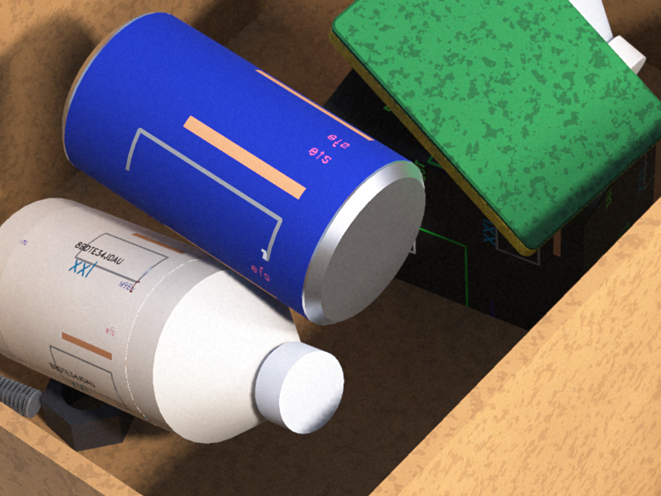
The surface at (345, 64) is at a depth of 50 in.
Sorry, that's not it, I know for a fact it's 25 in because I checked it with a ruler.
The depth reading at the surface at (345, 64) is 25 in.
